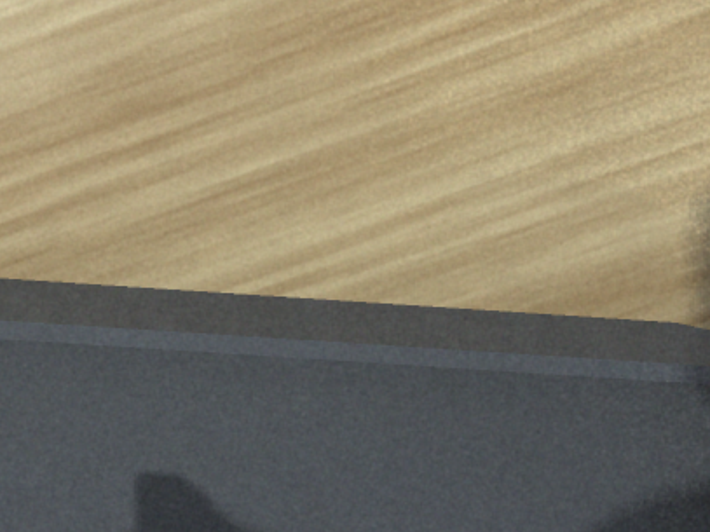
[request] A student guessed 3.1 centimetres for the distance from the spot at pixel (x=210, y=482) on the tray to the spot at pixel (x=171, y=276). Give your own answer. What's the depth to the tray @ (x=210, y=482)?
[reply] 20.1 centimetres.
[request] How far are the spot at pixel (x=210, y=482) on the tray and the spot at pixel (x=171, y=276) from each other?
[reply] 4 centimetres.
